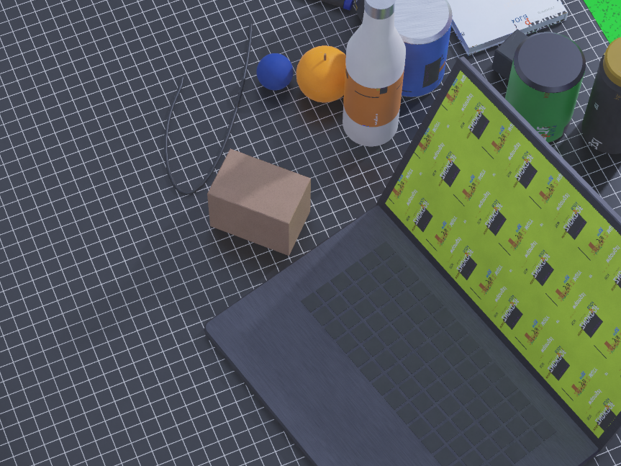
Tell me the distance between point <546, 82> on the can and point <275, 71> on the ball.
Approximately 0.29 m.
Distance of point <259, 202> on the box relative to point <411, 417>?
Approximately 0.26 m.
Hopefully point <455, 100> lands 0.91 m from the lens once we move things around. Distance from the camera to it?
Approximately 1.62 m.
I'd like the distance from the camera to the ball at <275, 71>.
Approximately 1.79 m.
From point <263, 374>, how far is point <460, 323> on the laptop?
Approximately 0.21 m.
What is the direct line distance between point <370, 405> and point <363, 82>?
Approximately 0.32 m.
